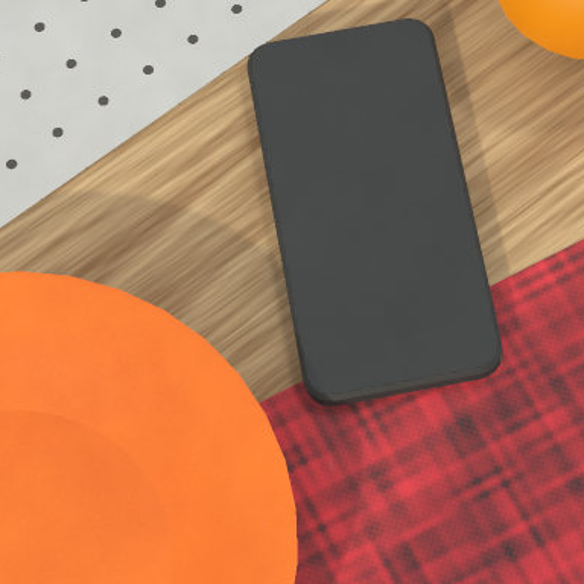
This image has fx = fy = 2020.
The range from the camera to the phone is 71.4 cm.
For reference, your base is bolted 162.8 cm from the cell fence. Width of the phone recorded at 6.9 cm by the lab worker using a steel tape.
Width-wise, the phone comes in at 6.9 cm.
